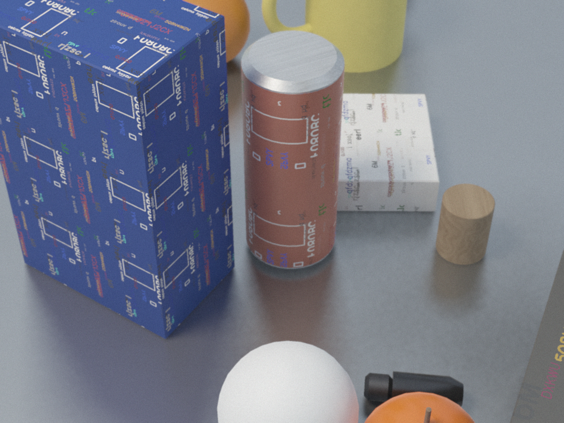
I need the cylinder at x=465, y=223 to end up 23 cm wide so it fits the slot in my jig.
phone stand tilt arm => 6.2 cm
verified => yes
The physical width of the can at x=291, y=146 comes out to 5.2 cm.
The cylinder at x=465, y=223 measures 2.9 cm across.
